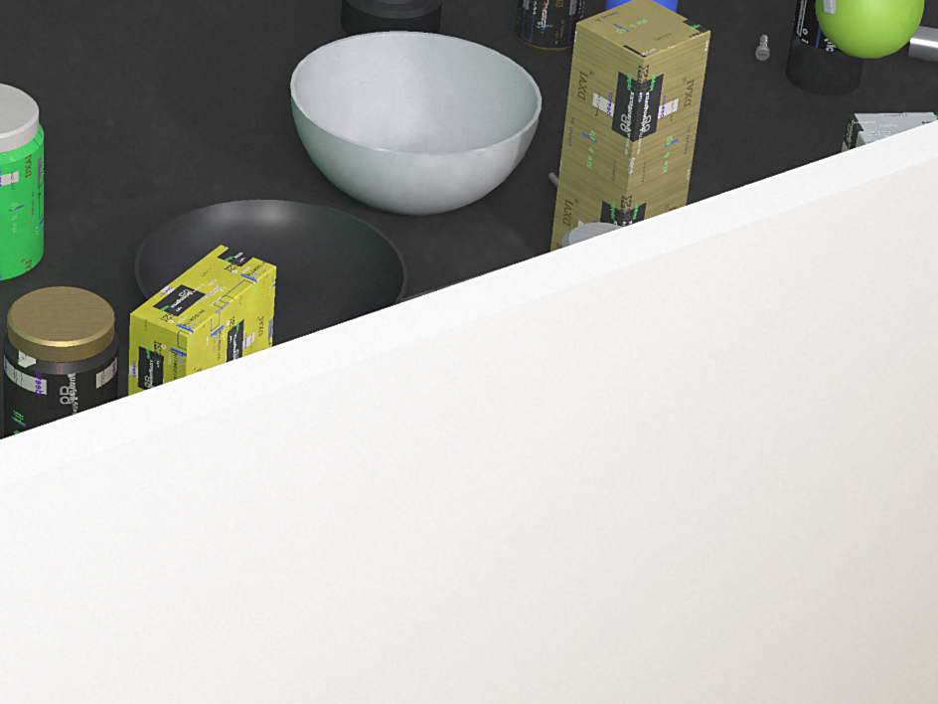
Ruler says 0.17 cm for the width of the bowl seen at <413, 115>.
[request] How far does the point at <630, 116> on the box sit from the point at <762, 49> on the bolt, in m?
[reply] 0.42 meters
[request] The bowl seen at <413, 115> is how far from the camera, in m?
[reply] 2.12 meters
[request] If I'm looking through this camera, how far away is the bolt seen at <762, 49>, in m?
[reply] 2.3 meters
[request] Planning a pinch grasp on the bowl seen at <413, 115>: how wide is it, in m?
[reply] About 0.17 meters, going by the photo. Is 0.17 cm a typo?
